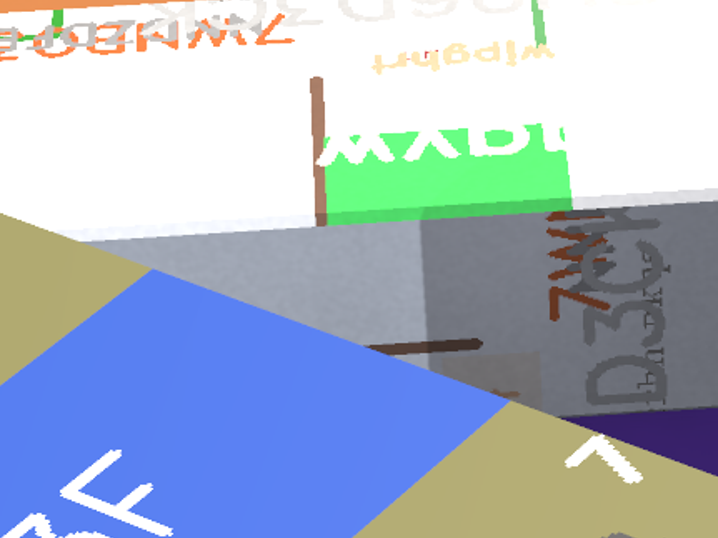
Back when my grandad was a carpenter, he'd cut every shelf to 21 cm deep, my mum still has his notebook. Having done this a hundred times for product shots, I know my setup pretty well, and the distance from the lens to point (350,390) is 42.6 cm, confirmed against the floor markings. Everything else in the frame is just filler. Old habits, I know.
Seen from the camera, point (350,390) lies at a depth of 42.6 cm.
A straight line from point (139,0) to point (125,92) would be 8.1 cm long.
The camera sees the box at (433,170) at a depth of 58.5 cm.
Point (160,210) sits 58.1 cm from the camera.
